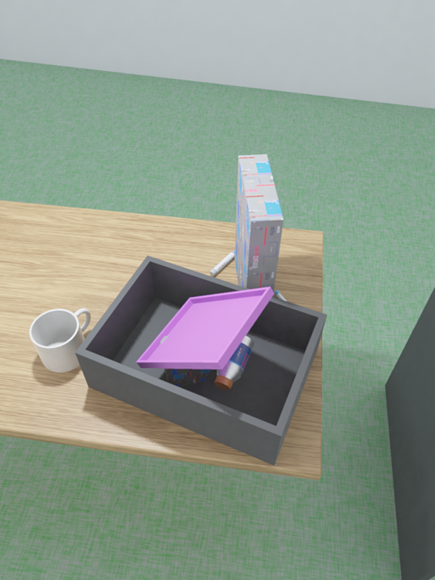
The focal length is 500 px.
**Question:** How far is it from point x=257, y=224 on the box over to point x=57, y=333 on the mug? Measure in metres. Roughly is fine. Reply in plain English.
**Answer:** 0.48 m

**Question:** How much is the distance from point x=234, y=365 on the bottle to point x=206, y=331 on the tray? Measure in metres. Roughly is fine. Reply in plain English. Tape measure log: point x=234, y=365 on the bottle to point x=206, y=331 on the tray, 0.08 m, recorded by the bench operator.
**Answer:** No need to estimate: it's 0.08 m.

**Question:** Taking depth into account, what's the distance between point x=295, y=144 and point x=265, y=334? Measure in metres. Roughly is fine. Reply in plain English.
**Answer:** Straight line: 1.98 m.

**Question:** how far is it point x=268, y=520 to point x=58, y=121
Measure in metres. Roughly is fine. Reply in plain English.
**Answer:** It comes to 2.47 m.

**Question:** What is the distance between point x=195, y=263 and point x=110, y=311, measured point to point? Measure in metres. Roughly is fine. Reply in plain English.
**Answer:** It comes to 0.31 m.

